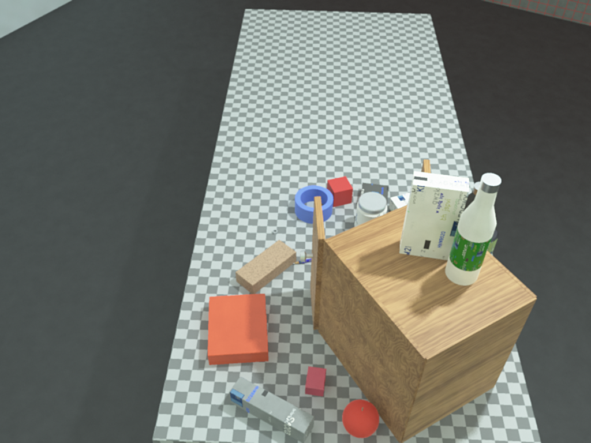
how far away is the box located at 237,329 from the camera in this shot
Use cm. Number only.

134.7

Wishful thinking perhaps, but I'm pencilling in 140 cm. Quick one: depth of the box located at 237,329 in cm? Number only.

134.7

